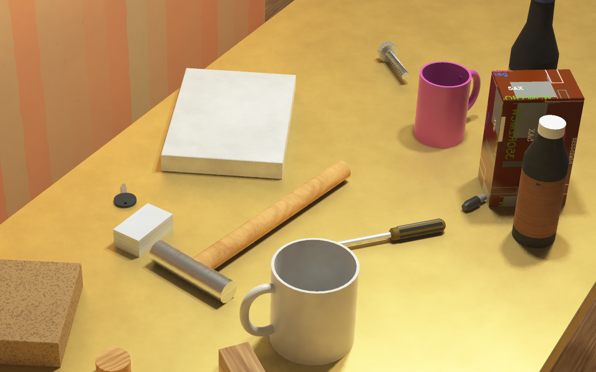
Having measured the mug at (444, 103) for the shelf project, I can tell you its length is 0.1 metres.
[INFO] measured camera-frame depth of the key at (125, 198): 1.4 metres.
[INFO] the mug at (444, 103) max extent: 0.1 metres.
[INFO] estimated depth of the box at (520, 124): 1.4 metres.
